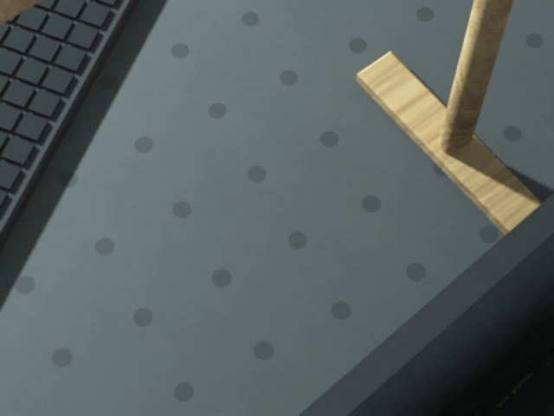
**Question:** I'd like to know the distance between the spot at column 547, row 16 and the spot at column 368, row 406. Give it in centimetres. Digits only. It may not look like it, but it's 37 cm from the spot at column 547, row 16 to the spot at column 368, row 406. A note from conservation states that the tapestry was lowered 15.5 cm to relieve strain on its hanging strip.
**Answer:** 37

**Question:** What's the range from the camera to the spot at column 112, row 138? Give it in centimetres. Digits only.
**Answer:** 72.2

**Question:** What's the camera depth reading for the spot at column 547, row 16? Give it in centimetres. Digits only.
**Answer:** 76.4

